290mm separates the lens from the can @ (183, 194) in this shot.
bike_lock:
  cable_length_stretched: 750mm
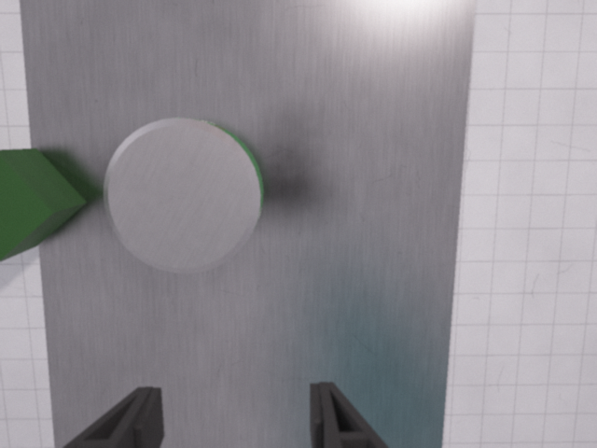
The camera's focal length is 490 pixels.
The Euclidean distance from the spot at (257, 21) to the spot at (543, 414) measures 343mm.
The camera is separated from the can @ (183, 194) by 290mm.
